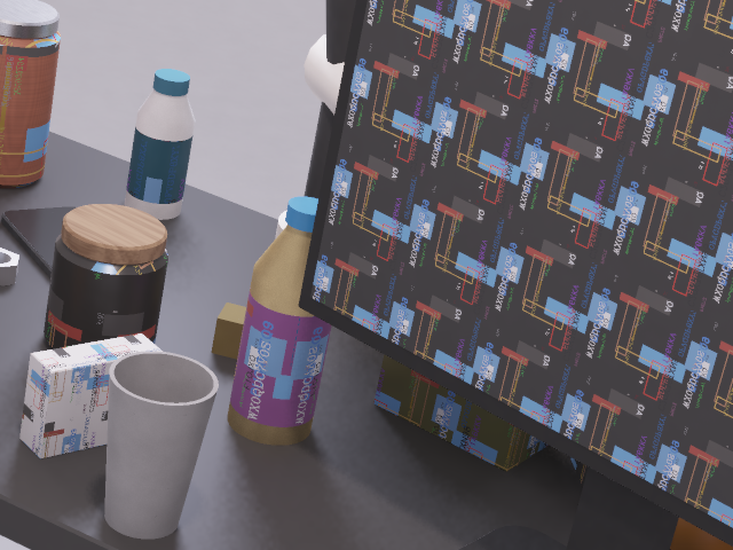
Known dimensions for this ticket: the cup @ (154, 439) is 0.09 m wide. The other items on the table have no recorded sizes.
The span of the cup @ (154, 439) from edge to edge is 0.09 m.
